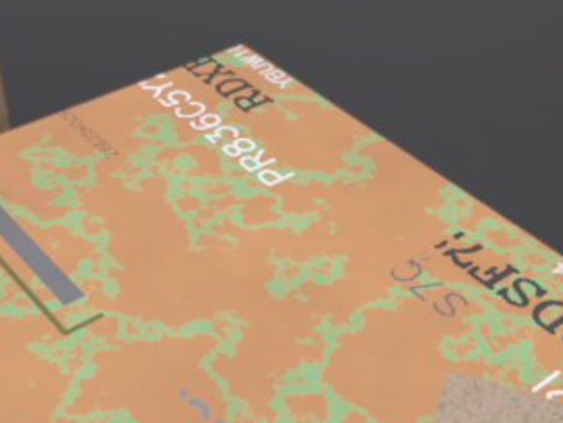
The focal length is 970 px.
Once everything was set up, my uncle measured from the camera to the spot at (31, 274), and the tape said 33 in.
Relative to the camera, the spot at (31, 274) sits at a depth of 33 in.
